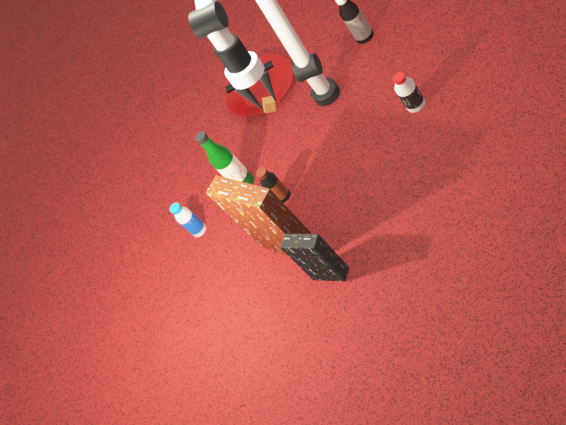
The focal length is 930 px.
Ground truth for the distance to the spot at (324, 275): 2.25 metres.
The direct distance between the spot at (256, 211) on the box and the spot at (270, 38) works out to 0.86 metres.
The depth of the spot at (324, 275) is 2.25 metres.
